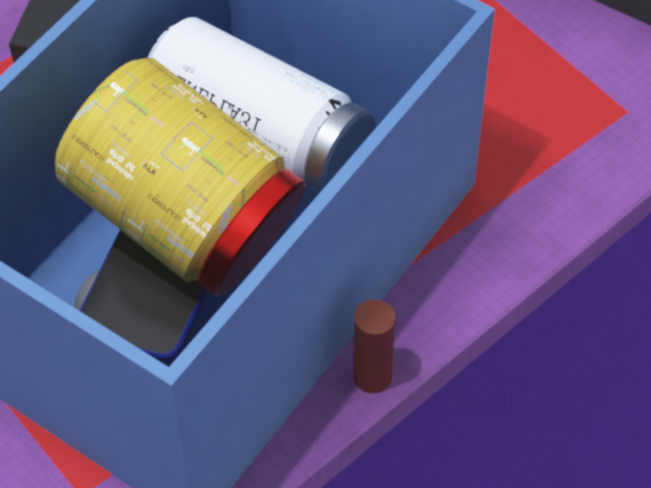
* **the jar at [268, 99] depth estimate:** 37 inches
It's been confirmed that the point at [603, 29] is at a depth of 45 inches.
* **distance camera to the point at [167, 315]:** 36 inches
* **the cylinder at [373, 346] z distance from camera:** 37 inches
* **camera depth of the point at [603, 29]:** 45 inches
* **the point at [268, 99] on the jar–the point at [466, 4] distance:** 5 inches
